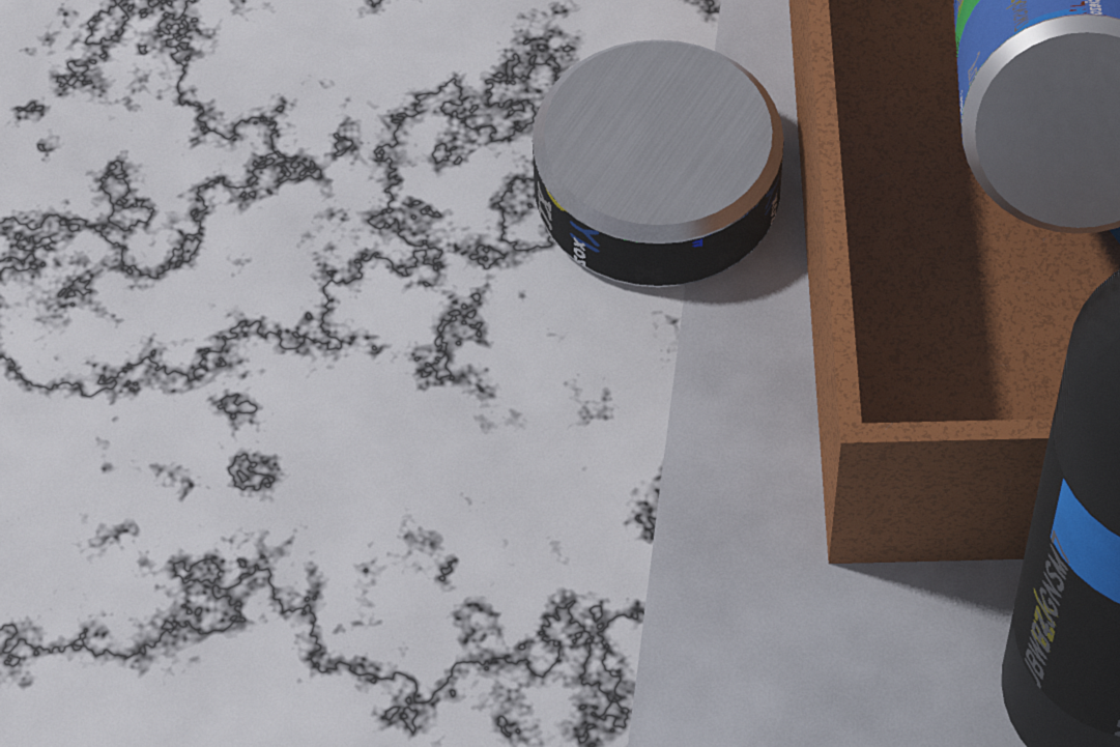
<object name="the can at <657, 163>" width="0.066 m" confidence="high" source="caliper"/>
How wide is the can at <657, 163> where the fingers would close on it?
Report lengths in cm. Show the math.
Actual span ≈ 6.6 cm (given)
There's nothing to calculate: the width is 6.6 cm.
